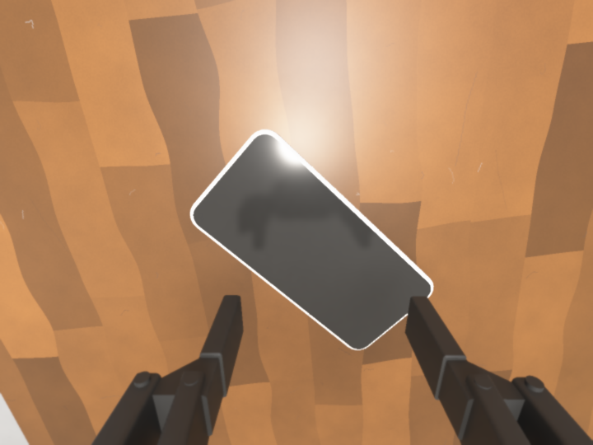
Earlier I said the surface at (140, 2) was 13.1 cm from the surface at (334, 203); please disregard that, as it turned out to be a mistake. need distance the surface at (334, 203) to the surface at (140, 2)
13.7 cm
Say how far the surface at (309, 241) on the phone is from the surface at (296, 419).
15.3 cm
